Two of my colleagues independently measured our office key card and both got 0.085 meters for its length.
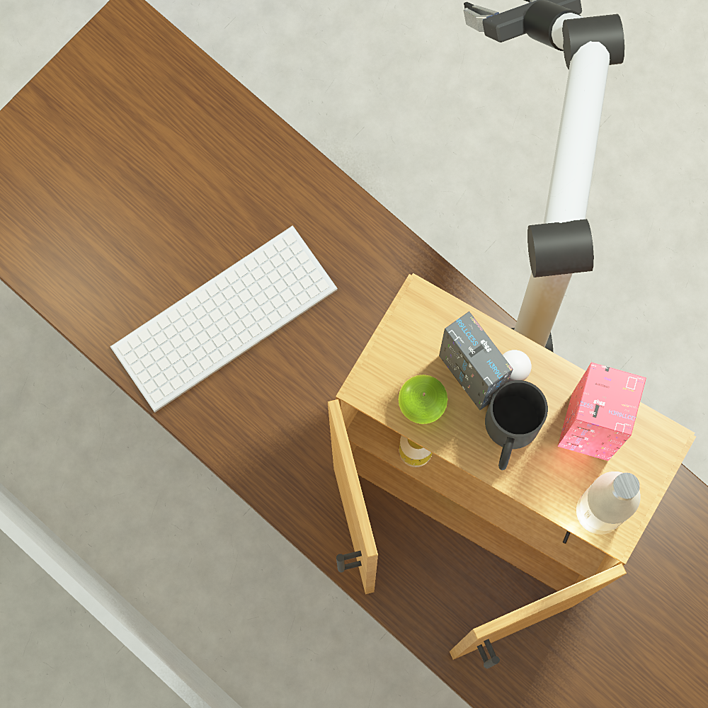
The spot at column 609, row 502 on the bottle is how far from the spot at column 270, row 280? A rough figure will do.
about 1 meter

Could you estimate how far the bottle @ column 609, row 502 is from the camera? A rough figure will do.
about 2.1 meters

